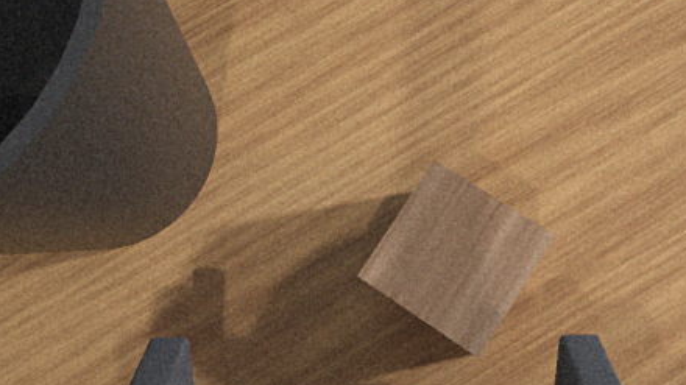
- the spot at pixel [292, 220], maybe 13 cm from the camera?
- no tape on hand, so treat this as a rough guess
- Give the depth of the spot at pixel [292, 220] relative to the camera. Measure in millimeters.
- It's roughly 176 millimetres from the lens.
